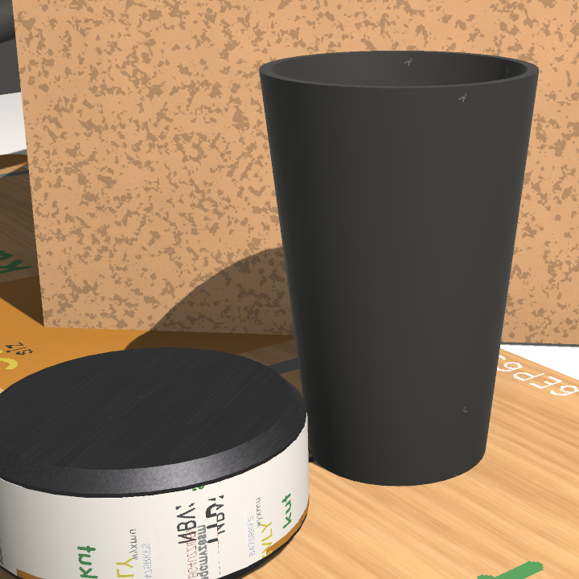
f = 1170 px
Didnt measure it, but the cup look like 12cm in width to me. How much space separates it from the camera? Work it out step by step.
Real size ≈ 6.3 cm
Endpoints: (285, 268), (511, 268)
Size in pixels = 511 - 285 = 226 px
Distance = focal length · real size / size in pixels = 1170 · 6.3 / 226 = 32.6 cm
